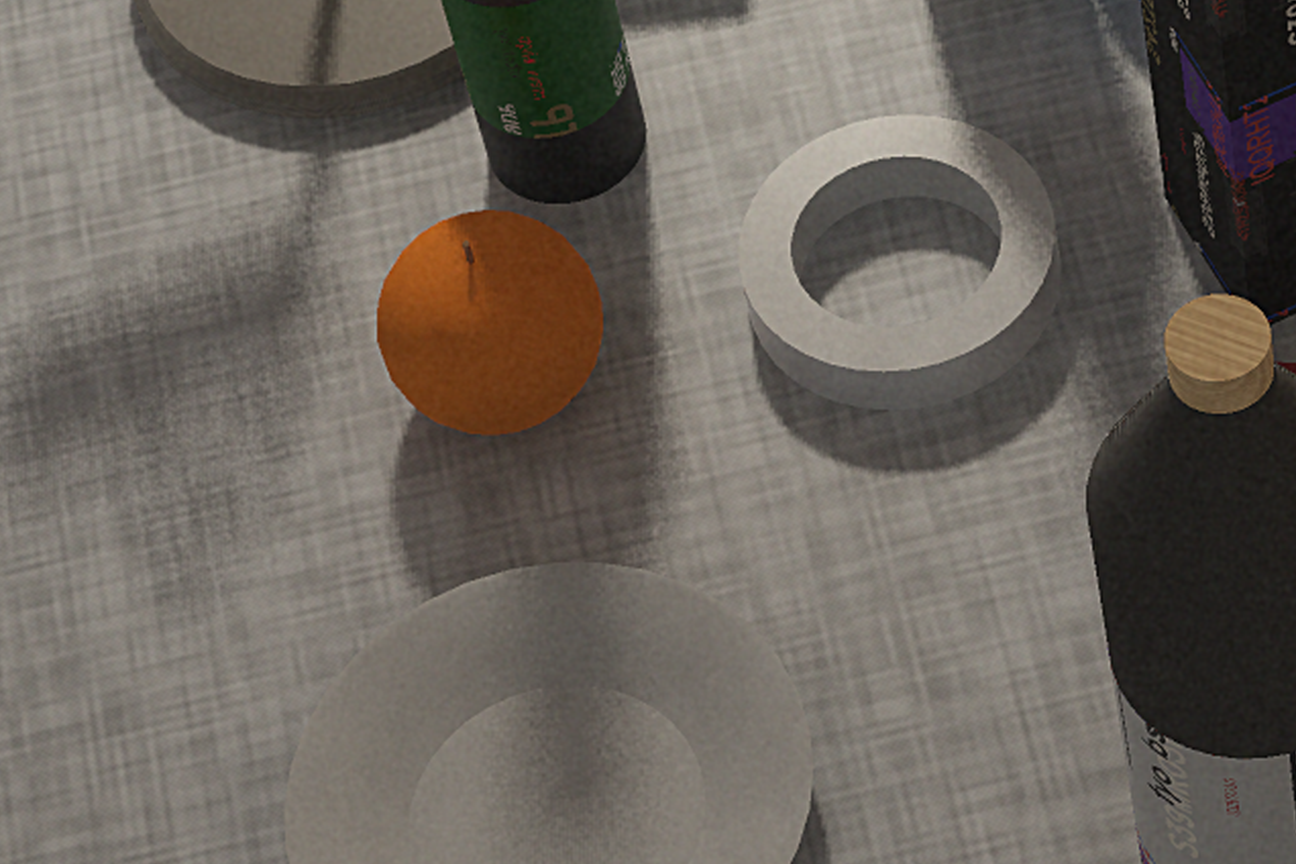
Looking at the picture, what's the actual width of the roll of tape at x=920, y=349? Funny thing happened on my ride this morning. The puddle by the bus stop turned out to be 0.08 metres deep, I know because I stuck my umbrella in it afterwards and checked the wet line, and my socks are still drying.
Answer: 0.11 metres.
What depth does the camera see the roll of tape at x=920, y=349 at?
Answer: 1.8 metres.
